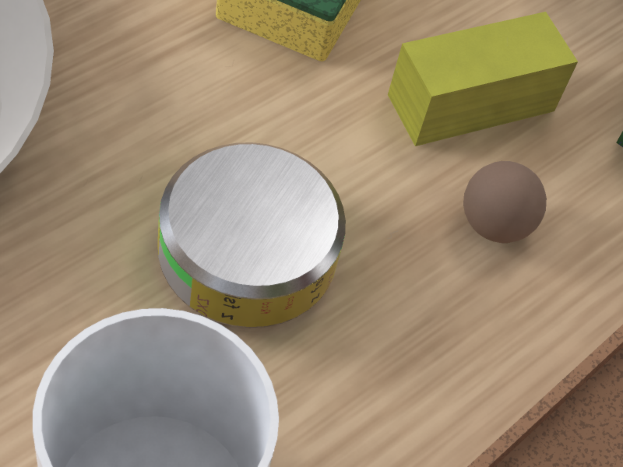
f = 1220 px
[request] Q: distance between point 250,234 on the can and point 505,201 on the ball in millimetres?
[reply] About 122 millimetres.
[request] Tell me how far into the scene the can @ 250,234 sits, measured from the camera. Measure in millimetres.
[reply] Roughly 542 millimetres from the viewpoint.
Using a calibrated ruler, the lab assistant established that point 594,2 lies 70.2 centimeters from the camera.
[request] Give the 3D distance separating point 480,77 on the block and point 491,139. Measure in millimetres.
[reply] Straight line: 44 millimetres.
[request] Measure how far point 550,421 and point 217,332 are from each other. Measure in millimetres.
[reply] I get 179 millimetres.
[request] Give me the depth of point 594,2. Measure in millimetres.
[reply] 702 millimetres, going by the figure you gave.
